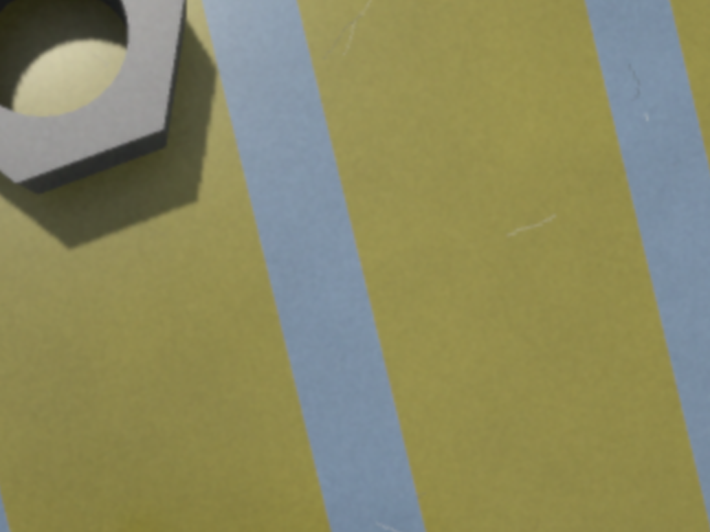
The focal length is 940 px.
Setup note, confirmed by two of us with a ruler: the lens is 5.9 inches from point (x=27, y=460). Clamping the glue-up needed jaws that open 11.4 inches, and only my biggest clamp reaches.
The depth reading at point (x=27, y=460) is 5.9 inches.
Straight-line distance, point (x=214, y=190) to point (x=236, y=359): 1.1 inches.
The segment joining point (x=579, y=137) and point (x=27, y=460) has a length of 4.3 inches.
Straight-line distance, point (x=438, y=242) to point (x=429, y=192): 0.3 inches.
